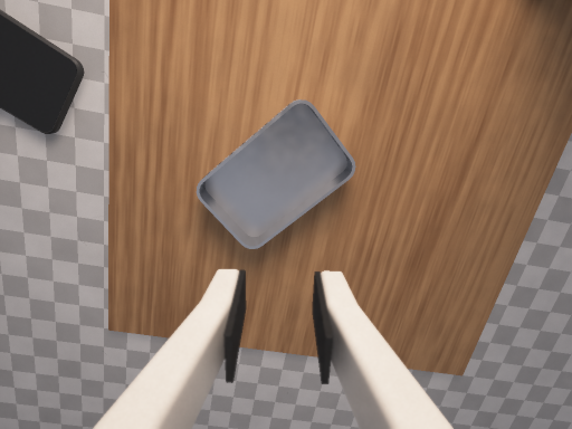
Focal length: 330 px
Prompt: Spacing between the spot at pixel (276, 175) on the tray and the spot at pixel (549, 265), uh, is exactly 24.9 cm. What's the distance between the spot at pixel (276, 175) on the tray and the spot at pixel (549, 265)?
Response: 24.9 cm

